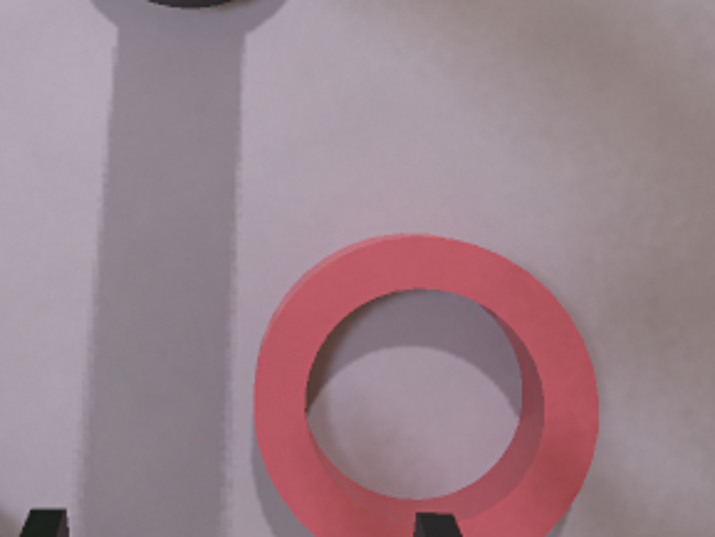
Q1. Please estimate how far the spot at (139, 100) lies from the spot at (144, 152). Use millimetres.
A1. 19 mm

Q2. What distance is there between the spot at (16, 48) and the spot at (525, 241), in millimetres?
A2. 194 mm

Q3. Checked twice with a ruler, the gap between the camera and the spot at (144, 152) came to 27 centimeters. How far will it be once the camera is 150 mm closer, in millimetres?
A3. 120 mm

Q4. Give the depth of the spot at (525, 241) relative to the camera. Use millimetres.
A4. 285 mm

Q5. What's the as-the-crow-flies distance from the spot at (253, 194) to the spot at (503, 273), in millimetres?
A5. 80 mm

